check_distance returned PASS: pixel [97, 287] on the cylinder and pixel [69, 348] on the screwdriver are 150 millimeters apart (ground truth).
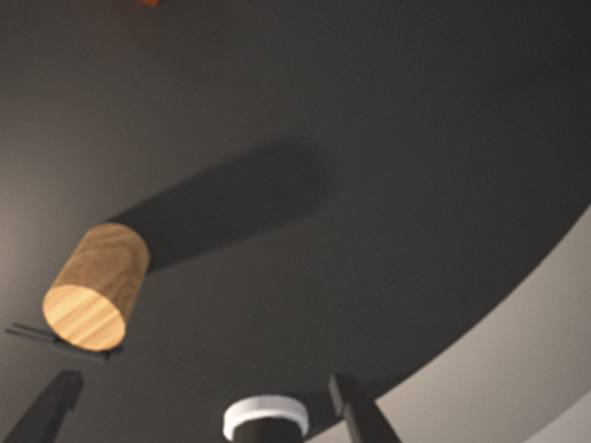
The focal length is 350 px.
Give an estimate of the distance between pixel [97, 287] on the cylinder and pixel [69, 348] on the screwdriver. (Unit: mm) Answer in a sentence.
The segment joining pixel [97, 287] on the cylinder and pixel [69, 348] on the screwdriver has a length of 150 millimeters.
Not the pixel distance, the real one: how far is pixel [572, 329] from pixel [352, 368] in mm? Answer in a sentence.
The straight-line distance between pixel [572, 329] and pixel [352, 368] is 2505 millimeters.
